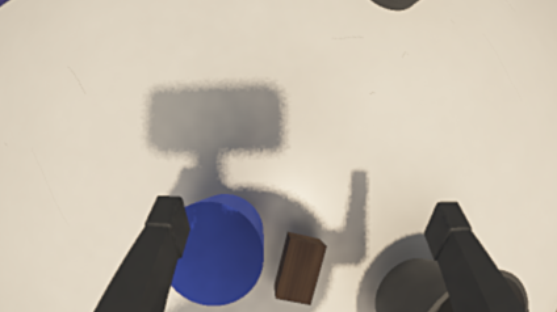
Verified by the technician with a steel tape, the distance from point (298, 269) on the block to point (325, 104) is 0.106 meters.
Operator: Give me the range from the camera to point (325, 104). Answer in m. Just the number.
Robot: 0.203
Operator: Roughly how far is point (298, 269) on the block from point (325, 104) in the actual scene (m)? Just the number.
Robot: 0.106
